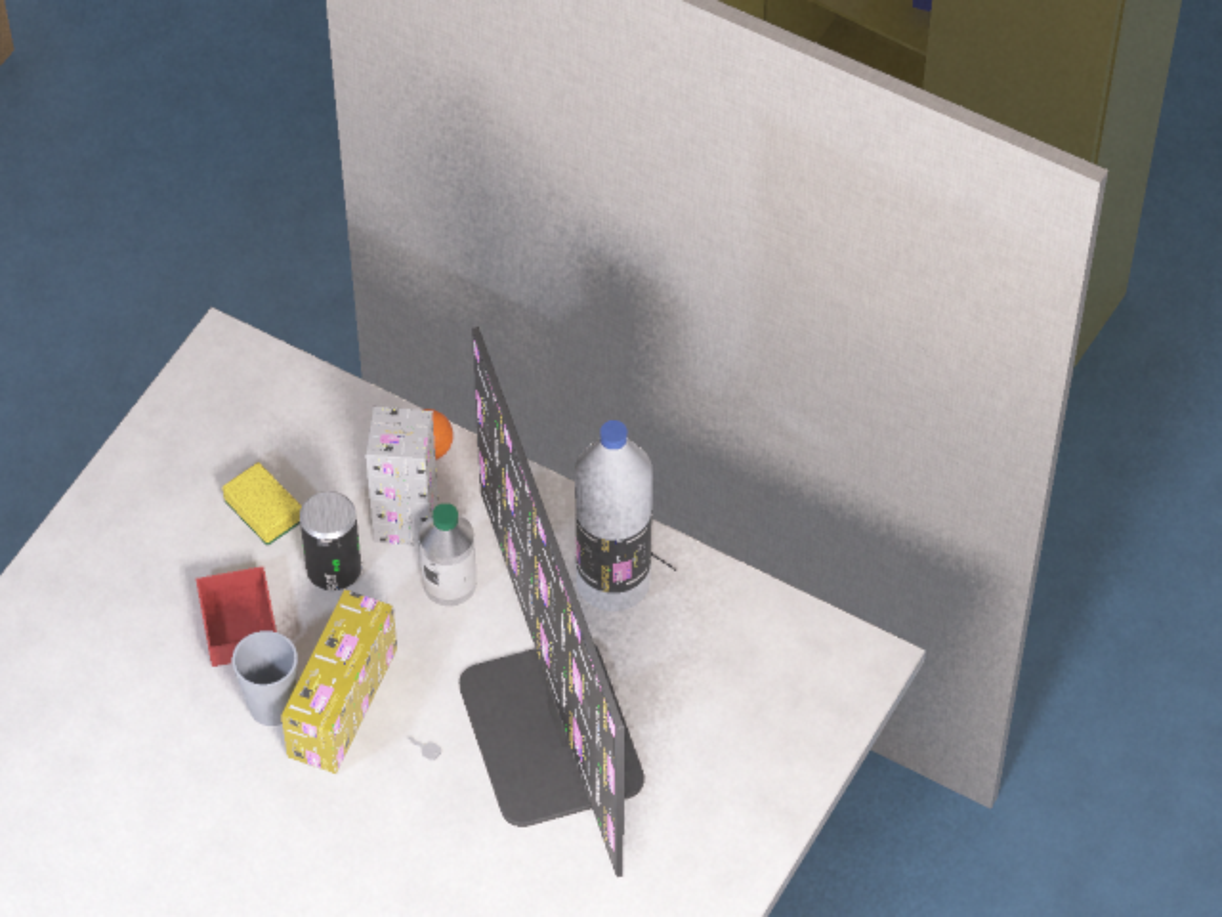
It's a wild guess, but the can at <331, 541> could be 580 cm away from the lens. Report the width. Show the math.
Distance ≈ 437.1 cm
Edges: (304, 543), (357, 537)
Size in pixels = √((357 − 304)² + (543 − 537)²) = 53 px
Focal length ≈ 3760 px
True size = distance × size in pixels ÷ focal length = 437.1 × 53 ÷ 3760 = 6.2 cm
